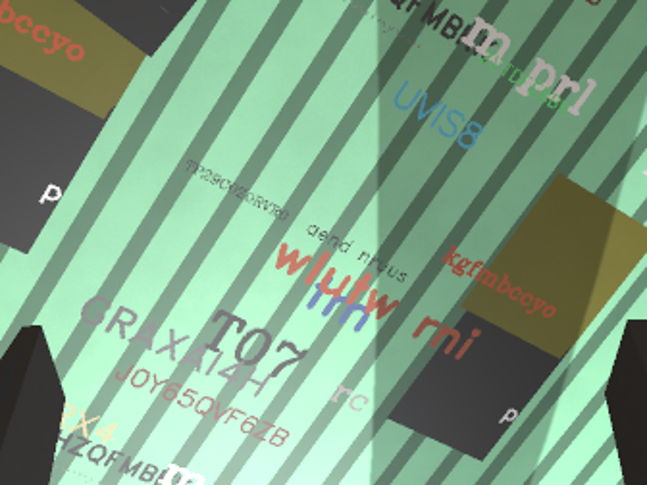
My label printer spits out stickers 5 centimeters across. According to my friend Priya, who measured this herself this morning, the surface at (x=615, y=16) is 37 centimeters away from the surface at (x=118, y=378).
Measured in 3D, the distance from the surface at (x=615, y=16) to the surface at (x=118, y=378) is 37 centimeters.
